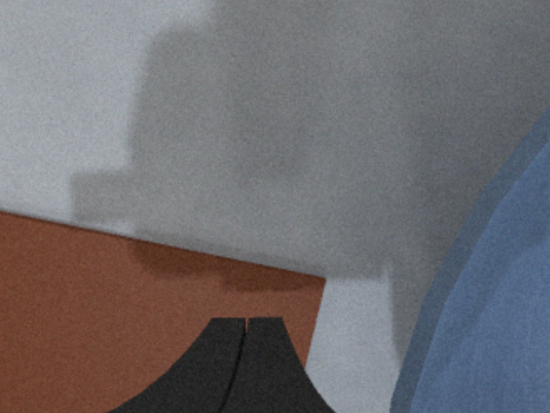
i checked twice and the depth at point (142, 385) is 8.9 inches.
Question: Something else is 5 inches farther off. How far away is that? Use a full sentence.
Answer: That comes to 13.9 inches.

